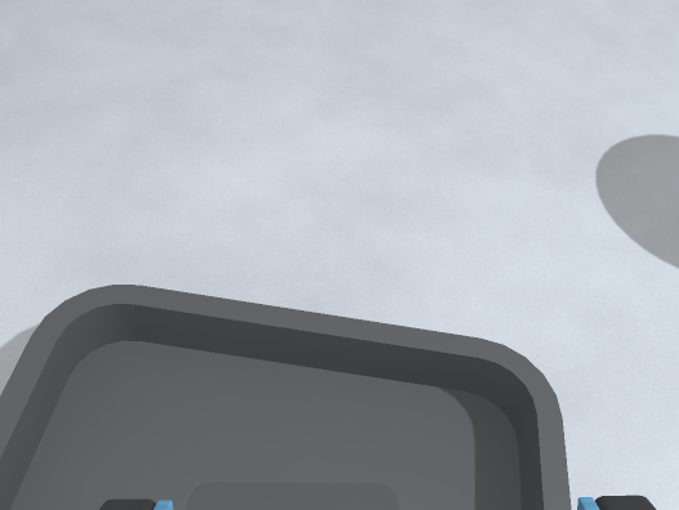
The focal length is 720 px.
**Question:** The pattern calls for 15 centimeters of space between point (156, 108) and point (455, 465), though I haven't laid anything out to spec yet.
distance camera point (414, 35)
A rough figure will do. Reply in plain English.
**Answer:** Along the camera's viewing axis, point (414, 35) is 32 centimeters out.

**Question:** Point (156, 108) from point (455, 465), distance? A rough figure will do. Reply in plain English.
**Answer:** The direct distance between point (156, 108) and point (455, 465) works out to 17 centimeters.

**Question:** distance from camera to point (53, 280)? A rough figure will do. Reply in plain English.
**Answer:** The depth of point (53, 280) is 21 centimeters.

